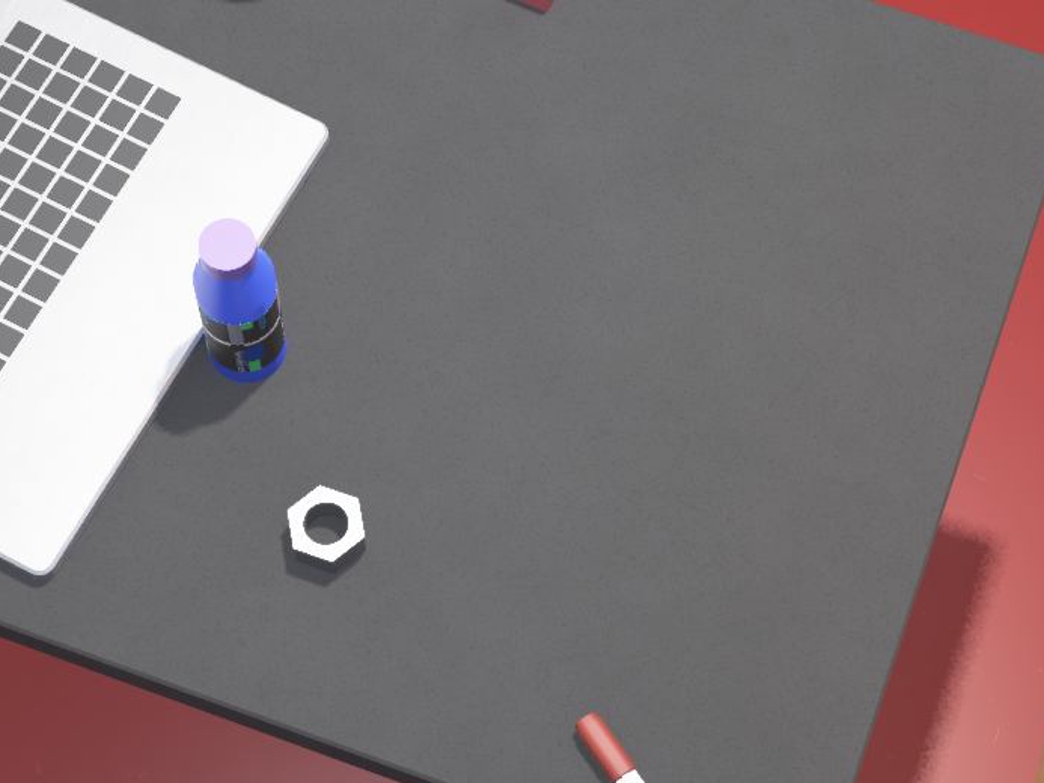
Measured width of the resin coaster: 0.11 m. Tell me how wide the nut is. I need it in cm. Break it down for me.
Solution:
Depth: about 134.1 cm
Opposite edges: (293, 535), (363, 524)
Size in pixels = sqrt((363 - 293)^2 + (535 - 524)^2) = 71 px
Focal length: about 2500 px
Physical size = depth * size in pixels / focal length = 134.1 * 71 / 2500 = 3.8 cm
